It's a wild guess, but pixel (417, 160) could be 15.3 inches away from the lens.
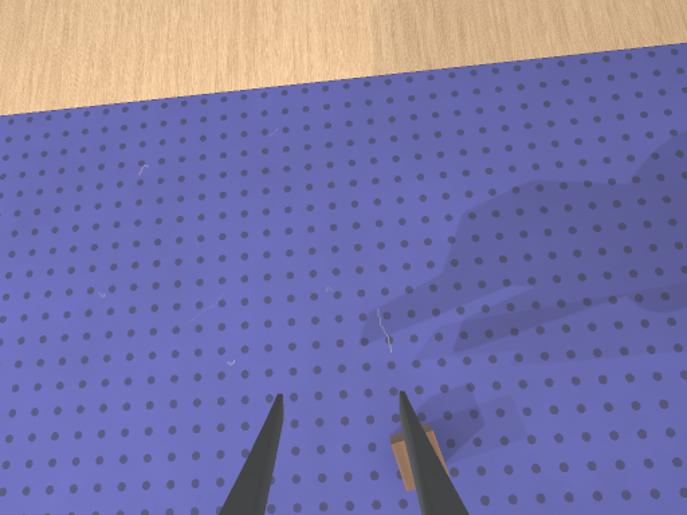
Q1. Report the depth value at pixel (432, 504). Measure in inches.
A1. approximately 4.8 inches

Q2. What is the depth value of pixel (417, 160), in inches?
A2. approximately 9.8 inches

